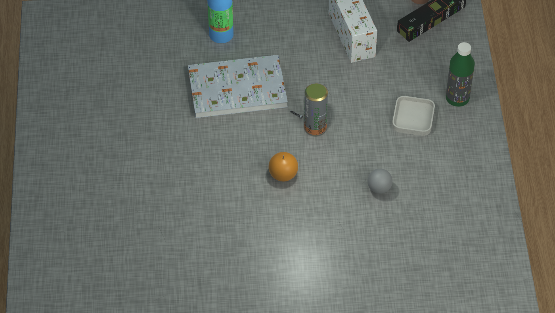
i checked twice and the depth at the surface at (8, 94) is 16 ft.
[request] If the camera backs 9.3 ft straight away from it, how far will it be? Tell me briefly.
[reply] It works out to 25.3 ft.
